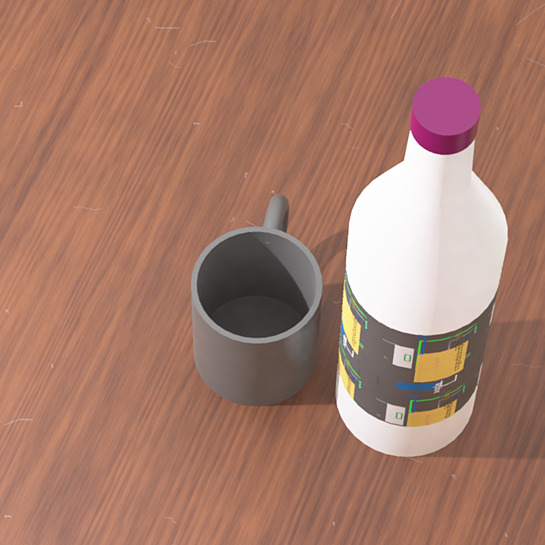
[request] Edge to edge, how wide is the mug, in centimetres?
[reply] 6.8 centimetres
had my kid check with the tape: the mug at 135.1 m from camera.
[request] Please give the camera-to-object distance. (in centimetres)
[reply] Roughly 135.1 centimetres. The 135.1 m figure must have the wrong number or unit.
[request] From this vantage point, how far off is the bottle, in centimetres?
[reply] 114 centimetres
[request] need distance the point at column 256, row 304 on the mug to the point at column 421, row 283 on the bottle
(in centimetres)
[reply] 22.3 centimetres
